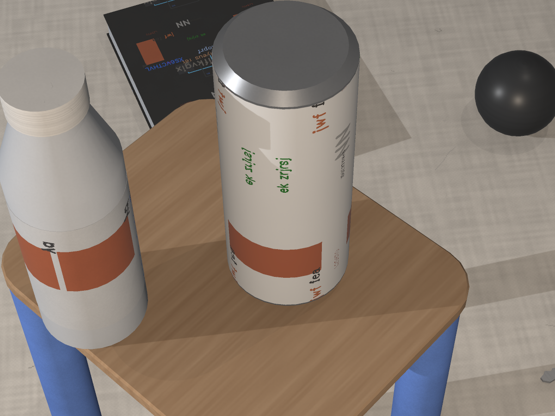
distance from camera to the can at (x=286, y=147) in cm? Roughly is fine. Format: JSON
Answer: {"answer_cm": 44}
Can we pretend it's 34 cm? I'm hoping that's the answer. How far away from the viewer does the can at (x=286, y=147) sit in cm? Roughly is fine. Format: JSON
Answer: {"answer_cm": 44}
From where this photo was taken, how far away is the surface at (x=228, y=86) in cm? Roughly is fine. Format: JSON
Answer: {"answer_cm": 43}
